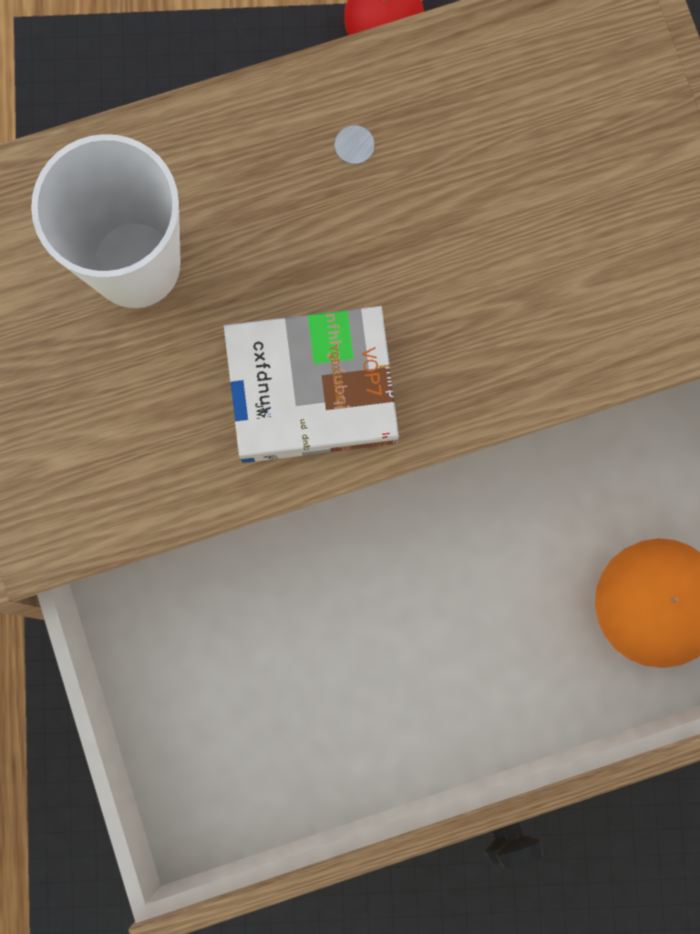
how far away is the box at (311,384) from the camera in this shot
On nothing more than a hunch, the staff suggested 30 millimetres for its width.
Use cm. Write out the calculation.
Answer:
Physical span ≈ 8.6 cm
Edge pixels: (231, 394), (390, 374)
Apparent span = √((390 − 231)² + (394 − 374)²) = 160 px
Focal length ≈ 1550 px
Distance = focal length × physical span ÷ apparent span = 1550 × 8.6 ÷ 160 = 83.3 cm
